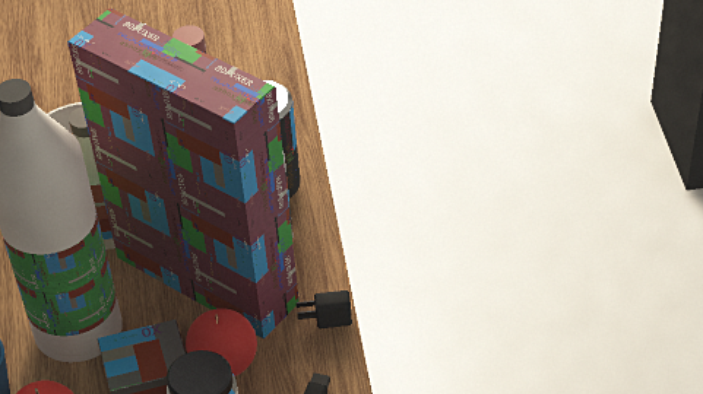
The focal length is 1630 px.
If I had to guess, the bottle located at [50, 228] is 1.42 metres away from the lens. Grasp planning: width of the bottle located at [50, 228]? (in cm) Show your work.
Distance ≈ 145.8 cm
Opposite edges: (2, 233), (93, 206)
Span in pixels = √((93 − 2)² + (233 − 206)²) = 95 px
Actual span = distance × span in pixels / focal length = 145.8 × 95 / 1630 = 8.5 cm
